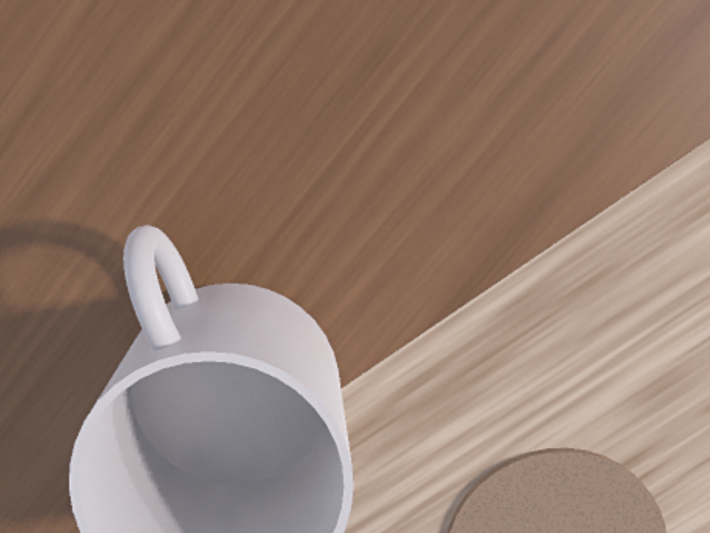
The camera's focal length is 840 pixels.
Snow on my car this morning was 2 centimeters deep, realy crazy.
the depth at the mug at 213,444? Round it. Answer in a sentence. The distance between the lens and the mug at 213,444 is 35 centimeters.
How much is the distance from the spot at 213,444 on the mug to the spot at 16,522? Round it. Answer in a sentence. Measured in 3D, the distance from the spot at 213,444 on the mug to the spot at 16,522 is 10 centimeters.
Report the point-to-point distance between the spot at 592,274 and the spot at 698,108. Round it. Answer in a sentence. The direct distance between the spot at 592,274 and the spot at 698,108 works out to 8 centimeters.
